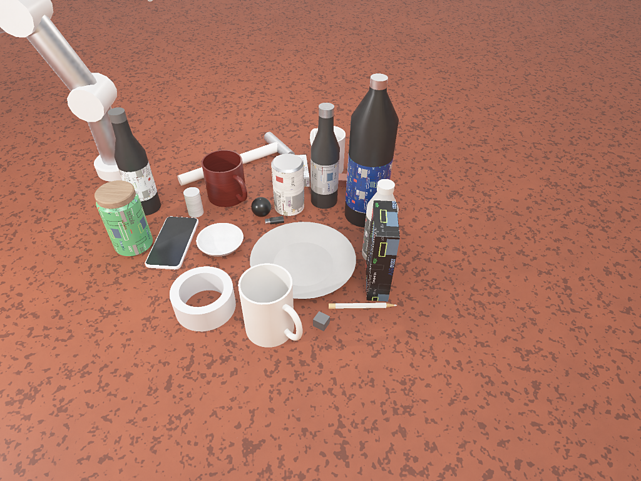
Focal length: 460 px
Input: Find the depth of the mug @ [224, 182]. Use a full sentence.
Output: Seen from the camera, the mug @ [224, 182] lies at a depth of 971 millimeters.
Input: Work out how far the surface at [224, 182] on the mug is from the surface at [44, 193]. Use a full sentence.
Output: The direct distance between the surface at [224, 182] on the mug and the surface at [44, 193] works out to 429 millimeters.
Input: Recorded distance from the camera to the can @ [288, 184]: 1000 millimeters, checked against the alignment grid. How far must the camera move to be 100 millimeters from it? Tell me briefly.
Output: Going by the figure you gave, it's 900 millimeters.
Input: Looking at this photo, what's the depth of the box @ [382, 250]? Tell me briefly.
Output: The depth of the box @ [382, 250] is 795 millimeters.
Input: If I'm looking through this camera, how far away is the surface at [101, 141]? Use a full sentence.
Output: Measured from the camera, the surface at [101, 141] is 1093 millimeters away.
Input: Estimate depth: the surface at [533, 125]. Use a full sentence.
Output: The z-distance from the camera to the surface at [533, 125] is 1383 millimeters.
